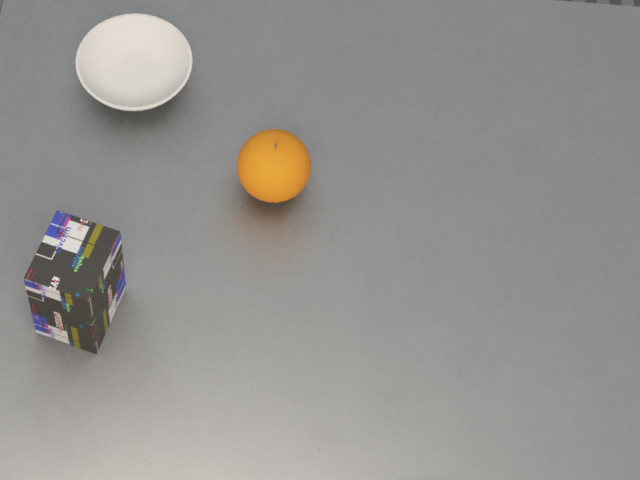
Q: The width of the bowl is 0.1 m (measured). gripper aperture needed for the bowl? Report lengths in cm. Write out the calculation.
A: Real span ≈ 10.0 cm (as stated)
No estimate is needed, so the answer is 10.0 cm.
